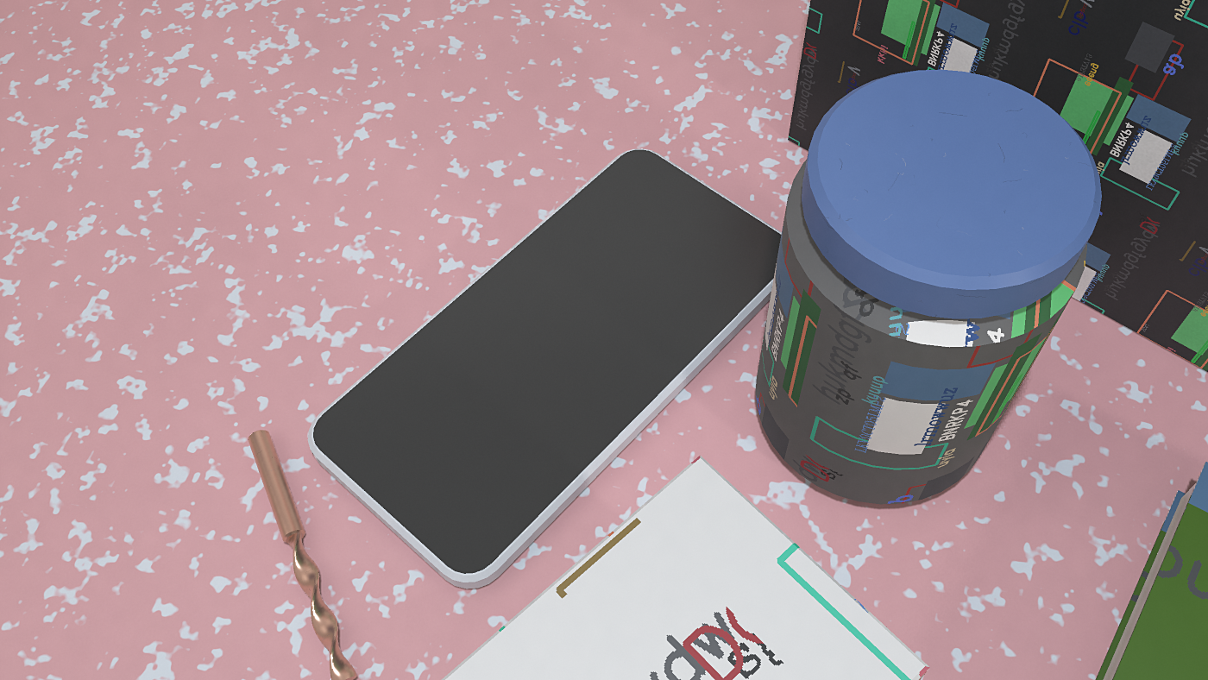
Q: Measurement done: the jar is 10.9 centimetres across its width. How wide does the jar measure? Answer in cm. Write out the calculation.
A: Actual size = 10.9 cm, as given
So the width is 10.9 cm.
